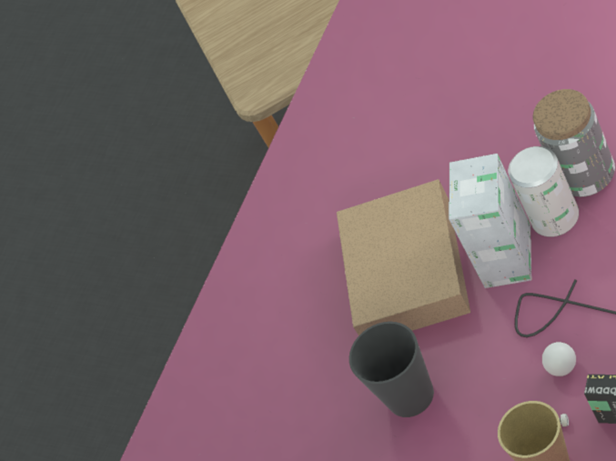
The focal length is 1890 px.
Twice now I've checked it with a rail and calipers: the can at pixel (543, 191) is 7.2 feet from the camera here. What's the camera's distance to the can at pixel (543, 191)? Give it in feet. 7.2 feet
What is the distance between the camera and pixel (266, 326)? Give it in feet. 7.7 feet
